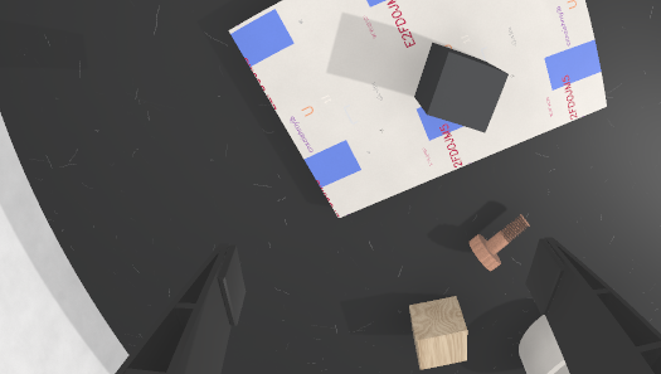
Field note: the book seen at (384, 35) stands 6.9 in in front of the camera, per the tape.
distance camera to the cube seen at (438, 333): 9.6 in.
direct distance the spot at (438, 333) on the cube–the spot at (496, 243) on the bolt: 2.8 in.
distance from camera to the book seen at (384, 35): 6.9 in.
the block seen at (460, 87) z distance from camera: 6.2 in.
